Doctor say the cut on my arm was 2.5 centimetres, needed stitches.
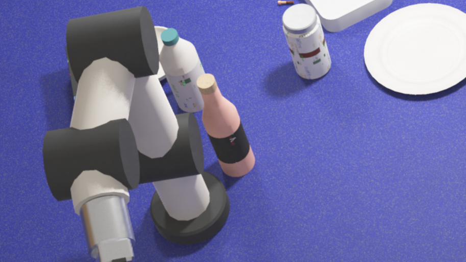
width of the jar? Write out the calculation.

Distance from the camera ≈ 230.2 cm
Edges: (288, 46), (324, 36)
Size in pixels = √((324 - 288)² + (46 - 36)²) = 37 px
Focal length ≈ 1320 px
Physical size = distance from the camera × size in pixels / focal length = 230.2 × 37 / 1320 = 6.5 cm
